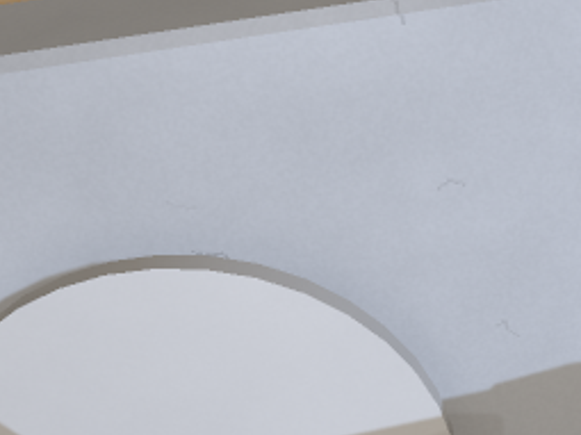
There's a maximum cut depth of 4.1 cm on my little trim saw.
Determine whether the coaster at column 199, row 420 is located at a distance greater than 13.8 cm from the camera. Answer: Yes
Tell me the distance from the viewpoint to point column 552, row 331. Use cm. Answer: 17.8 cm
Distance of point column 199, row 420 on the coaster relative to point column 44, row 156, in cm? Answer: 4.9 cm
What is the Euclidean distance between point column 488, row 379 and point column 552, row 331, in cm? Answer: 1.4 cm
